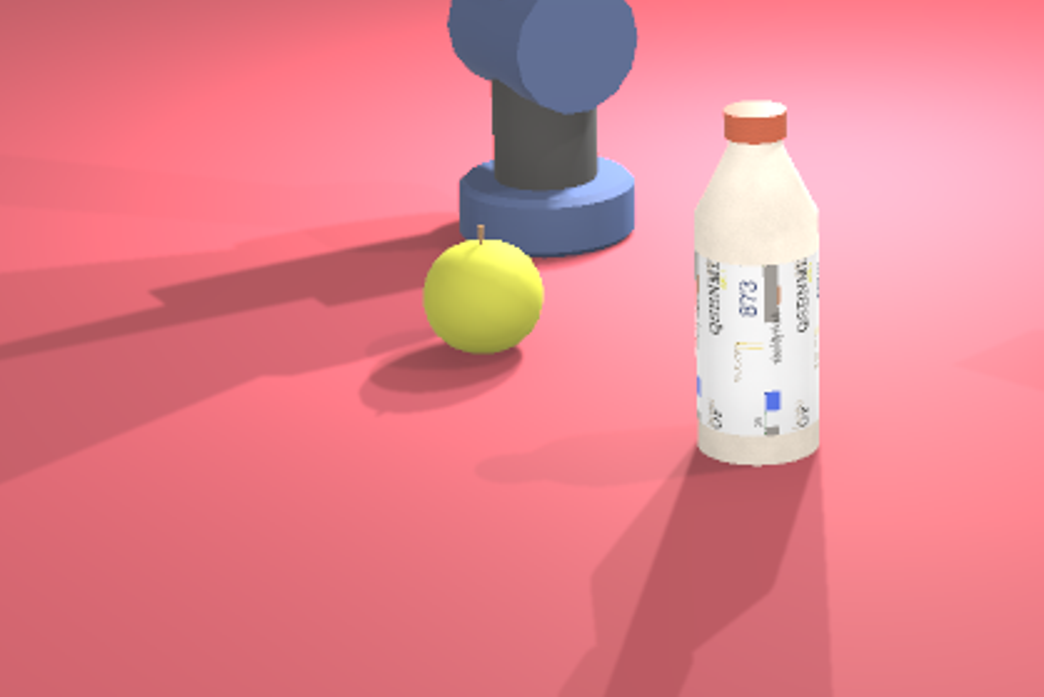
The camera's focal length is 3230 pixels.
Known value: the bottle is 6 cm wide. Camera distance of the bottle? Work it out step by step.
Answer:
True span ~ 6.0 cm (given)
Opposite edges: (695, 282), (817, 282)
Span in the image = 817 - 695 = 122 px
Depth = focal length * true span / span in the image = 3230 * 6.0 / 122 = 158.9 cm
